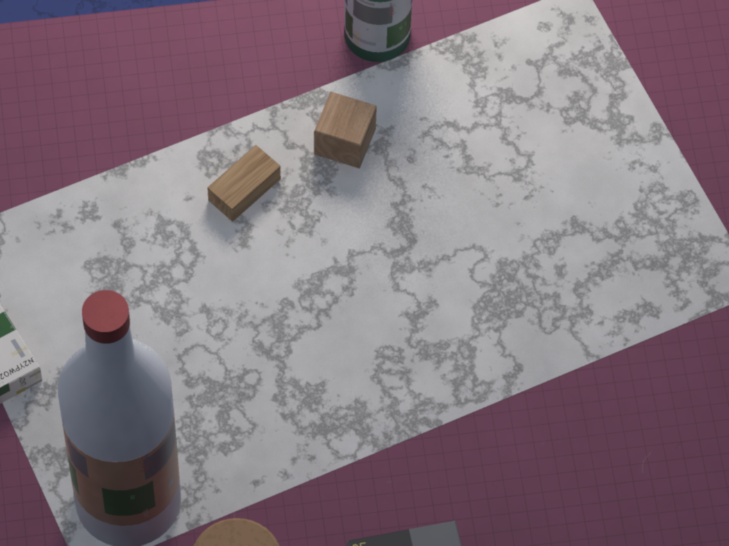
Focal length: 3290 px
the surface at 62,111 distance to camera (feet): 8.2
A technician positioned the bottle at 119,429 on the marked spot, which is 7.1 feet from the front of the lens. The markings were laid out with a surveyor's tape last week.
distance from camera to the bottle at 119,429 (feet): 7.1
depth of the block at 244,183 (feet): 8
